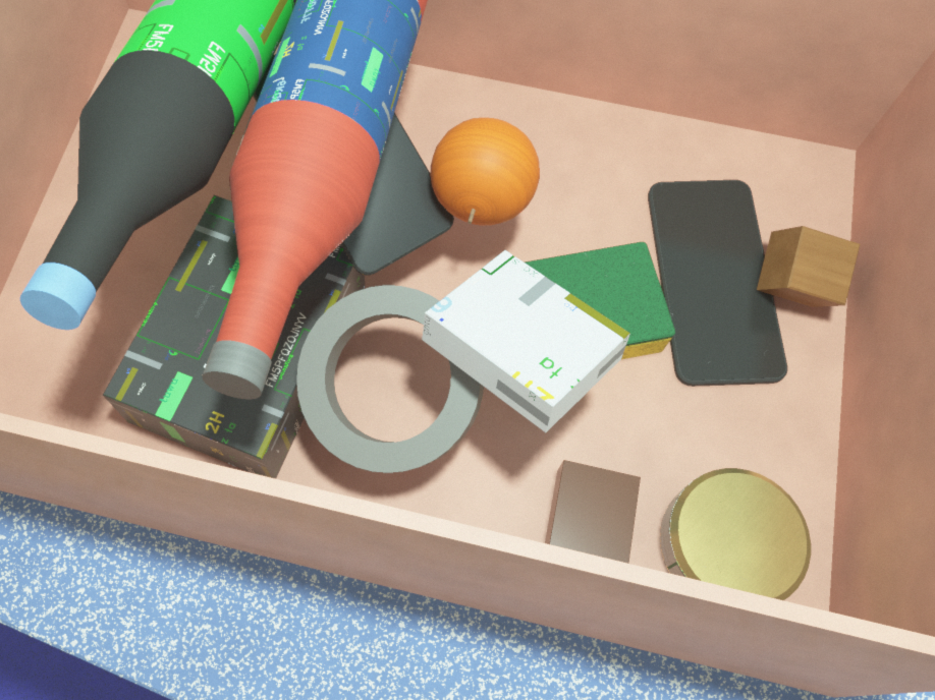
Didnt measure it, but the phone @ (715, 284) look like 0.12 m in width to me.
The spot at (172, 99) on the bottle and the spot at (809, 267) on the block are 0.42 m apart.
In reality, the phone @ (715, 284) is 0.071 m wide.
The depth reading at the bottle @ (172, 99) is 0.508 m.
